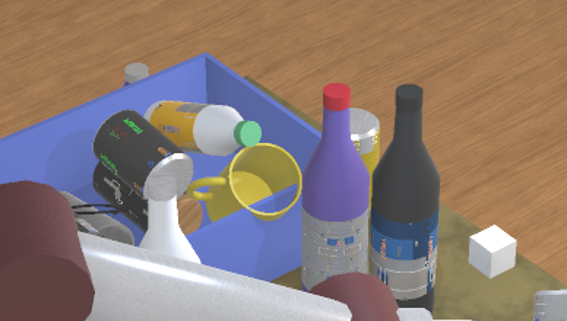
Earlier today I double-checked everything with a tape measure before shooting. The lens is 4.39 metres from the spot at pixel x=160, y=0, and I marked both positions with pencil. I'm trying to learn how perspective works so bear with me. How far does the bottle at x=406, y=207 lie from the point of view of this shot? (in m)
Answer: approx. 2.27 metres
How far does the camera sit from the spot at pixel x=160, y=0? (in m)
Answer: 4.39 metres
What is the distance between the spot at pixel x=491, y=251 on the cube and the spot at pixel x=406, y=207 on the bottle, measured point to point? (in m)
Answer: approx. 0.19 metres
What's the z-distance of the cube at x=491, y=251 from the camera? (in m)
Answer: approx. 2.41 metres
